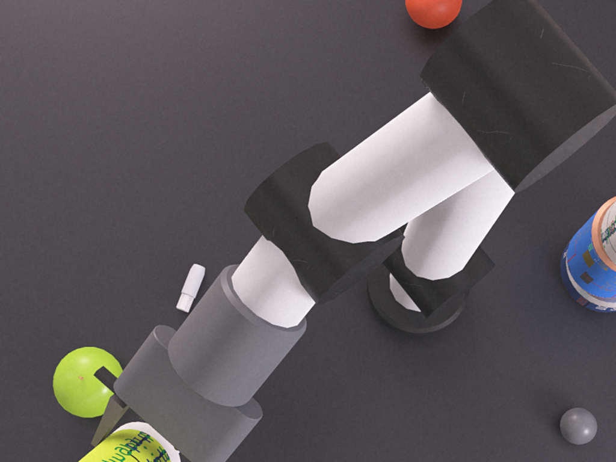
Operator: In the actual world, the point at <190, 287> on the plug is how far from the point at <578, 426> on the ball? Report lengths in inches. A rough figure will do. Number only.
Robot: 15
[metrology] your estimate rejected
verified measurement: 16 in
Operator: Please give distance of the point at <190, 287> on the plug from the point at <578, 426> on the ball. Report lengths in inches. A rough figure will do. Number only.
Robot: 16
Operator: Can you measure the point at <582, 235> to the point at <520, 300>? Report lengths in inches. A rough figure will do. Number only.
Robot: 5
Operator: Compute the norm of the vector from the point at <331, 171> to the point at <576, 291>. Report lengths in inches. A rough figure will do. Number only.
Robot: 19
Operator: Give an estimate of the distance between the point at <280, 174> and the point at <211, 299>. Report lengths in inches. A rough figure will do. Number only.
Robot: 4
